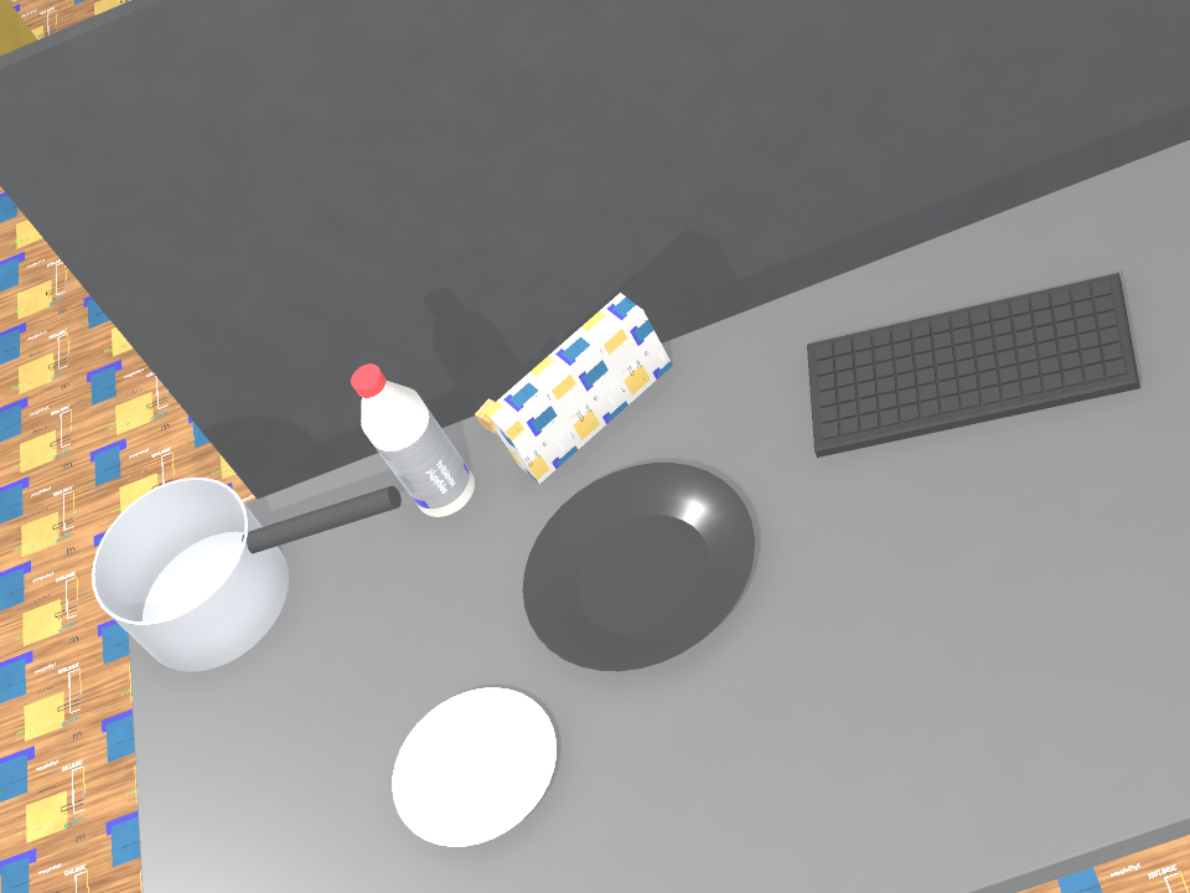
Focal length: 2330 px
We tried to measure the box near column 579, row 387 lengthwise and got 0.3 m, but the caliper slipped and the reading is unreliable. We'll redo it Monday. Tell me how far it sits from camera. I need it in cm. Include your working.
True size ≈ 18.4 cm
Endpoints: (510, 449), (651, 324)
Size in pixels = √((651 - 510)² + (449 - 324)²) = 188 px
Depth = focal length · true size / size in pixels = 2330 · 18.4 / 188 = 228.0 cm
